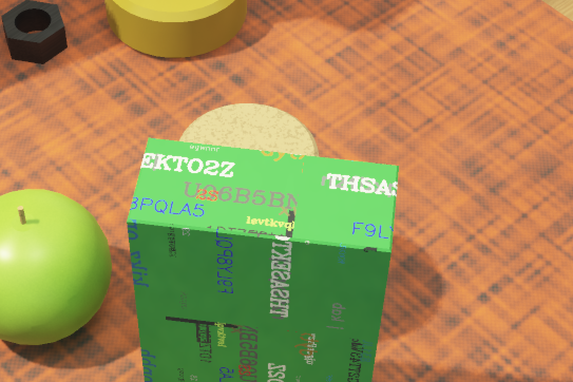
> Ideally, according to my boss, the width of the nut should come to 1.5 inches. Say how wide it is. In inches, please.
Roughly 1.3 inches
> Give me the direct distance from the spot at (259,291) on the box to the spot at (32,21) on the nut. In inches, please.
Roughly 12.9 inches
